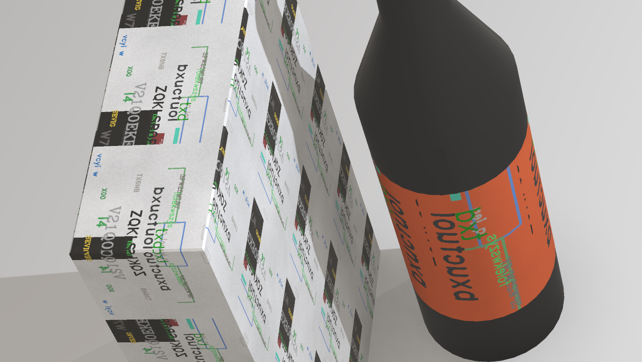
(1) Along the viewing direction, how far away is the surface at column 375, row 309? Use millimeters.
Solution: 1090 mm
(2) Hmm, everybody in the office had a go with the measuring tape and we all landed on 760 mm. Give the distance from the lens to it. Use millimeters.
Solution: 760 mm
